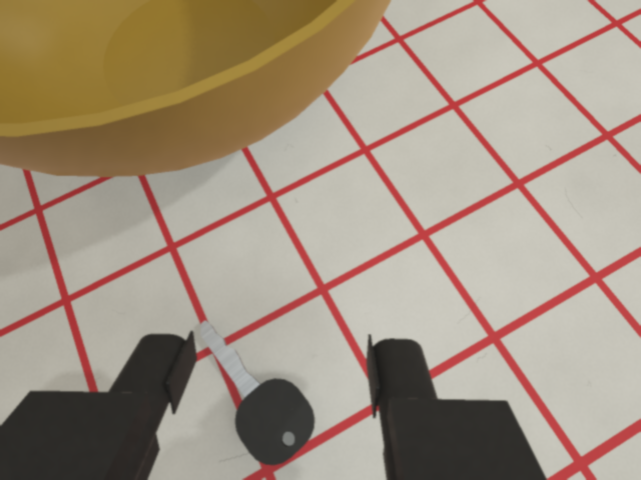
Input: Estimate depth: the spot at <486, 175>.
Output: About 6in.
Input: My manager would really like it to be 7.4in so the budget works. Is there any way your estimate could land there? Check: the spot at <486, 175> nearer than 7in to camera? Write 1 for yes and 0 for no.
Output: 1
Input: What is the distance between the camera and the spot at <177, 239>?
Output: Roughly 6in.
